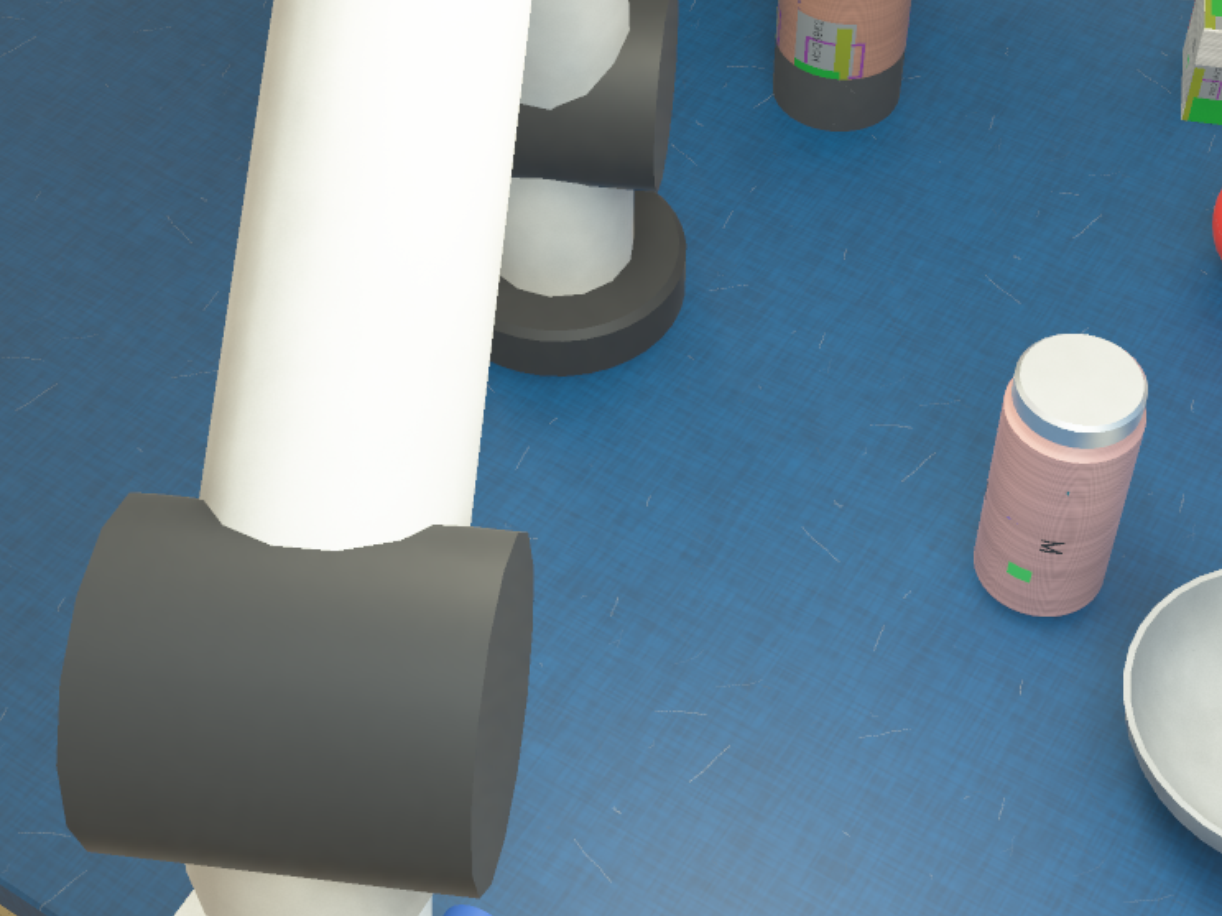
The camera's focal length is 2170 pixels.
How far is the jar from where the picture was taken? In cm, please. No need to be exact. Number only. 95
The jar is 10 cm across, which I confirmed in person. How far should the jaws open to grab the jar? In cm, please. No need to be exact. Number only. 10
